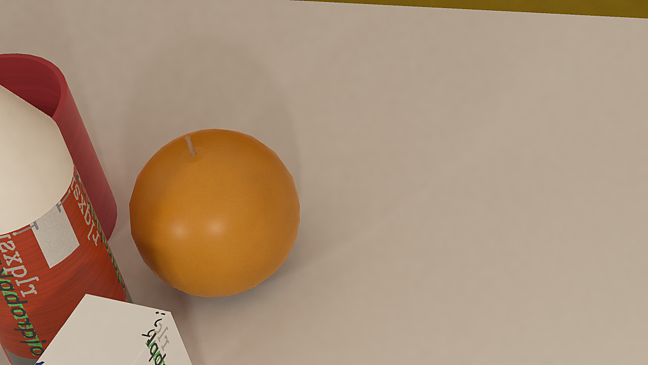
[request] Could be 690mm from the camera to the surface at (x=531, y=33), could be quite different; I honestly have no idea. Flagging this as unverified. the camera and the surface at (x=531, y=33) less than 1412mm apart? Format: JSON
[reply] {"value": true}
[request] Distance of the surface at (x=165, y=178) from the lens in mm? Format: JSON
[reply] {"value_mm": 807}
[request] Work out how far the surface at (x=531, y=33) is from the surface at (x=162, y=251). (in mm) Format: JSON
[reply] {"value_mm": 248}
